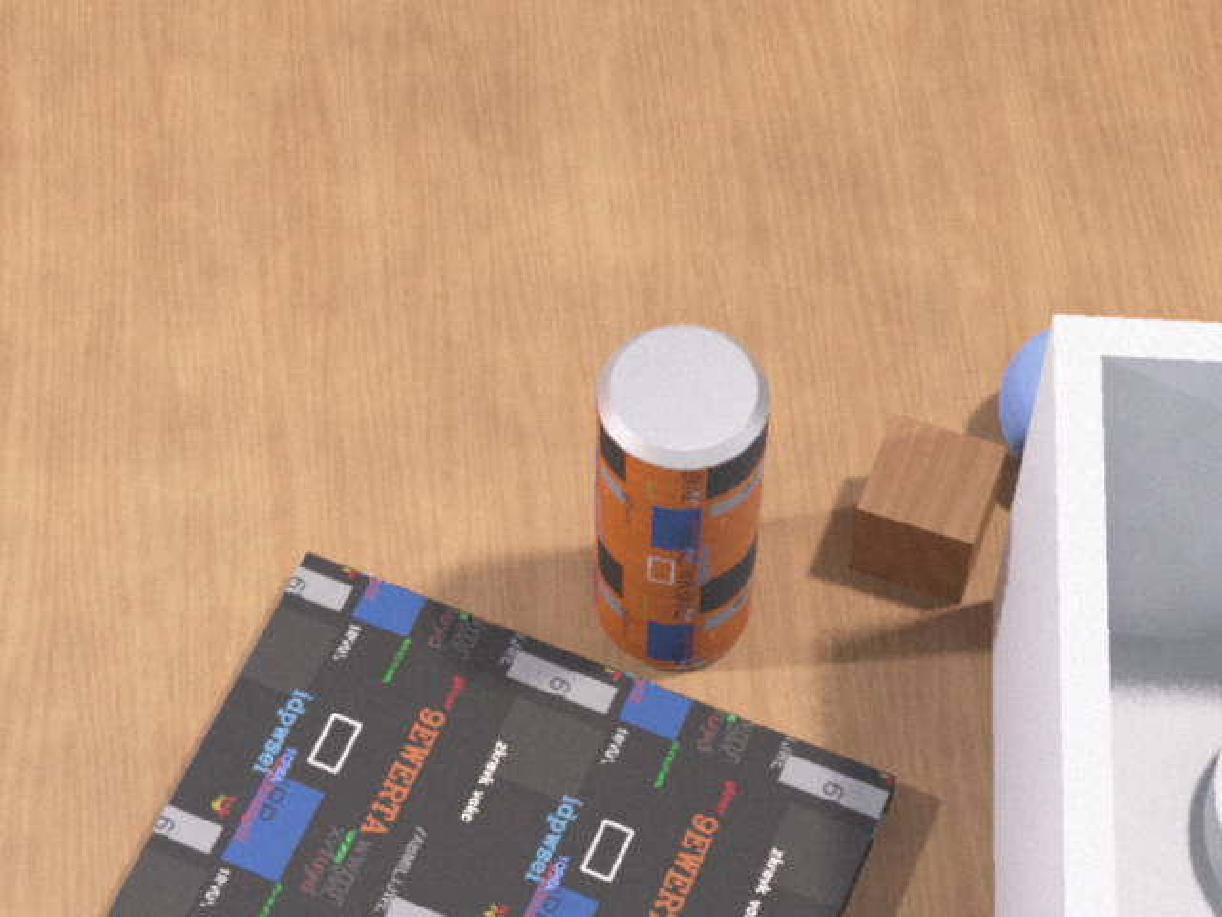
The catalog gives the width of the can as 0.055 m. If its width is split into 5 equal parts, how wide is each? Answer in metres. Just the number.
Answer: 0.011
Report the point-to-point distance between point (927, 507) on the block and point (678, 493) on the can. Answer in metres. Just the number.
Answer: 0.13
